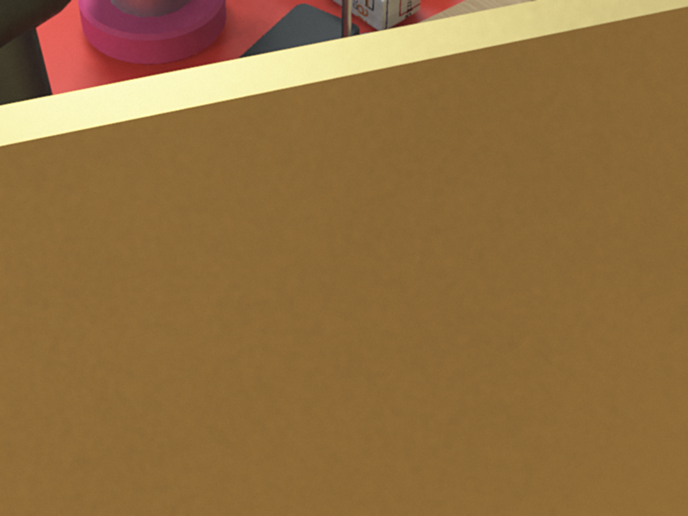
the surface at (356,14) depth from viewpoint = 1.421 metres
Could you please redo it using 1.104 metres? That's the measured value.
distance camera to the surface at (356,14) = 1.104 metres
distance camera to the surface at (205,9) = 1.069 metres
